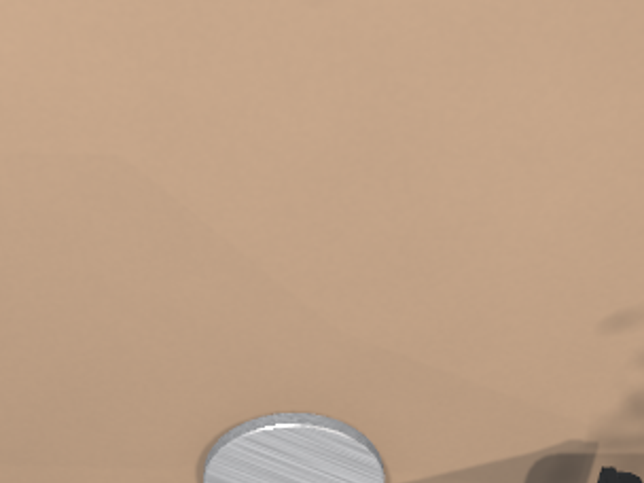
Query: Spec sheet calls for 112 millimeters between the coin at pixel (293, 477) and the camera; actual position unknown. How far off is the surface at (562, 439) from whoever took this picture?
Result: 124 millimeters
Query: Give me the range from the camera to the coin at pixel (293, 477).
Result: 124 millimeters
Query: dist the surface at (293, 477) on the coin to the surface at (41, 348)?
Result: 32 millimeters
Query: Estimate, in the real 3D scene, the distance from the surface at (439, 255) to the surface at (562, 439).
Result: 30 millimeters
